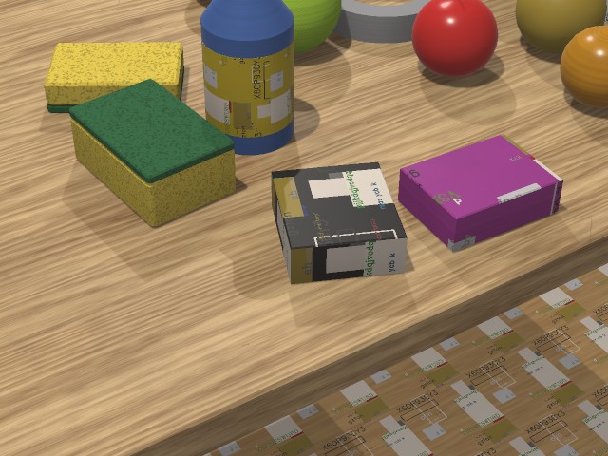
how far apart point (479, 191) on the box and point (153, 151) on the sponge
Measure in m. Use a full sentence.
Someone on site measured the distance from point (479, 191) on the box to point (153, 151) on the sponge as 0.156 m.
Measured point to point, point (479, 191) on the box and point (153, 151) on the sponge are 0.156 m apart.
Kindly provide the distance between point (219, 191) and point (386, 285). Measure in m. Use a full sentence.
The 3D distance between point (219, 191) and point (386, 285) comes to 0.101 m.
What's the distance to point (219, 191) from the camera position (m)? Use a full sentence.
Relative to the camera, point (219, 191) sits at a depth of 0.551 m.
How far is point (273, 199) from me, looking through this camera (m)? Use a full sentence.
Relative to the camera, point (273, 199) sits at a depth of 0.541 m.
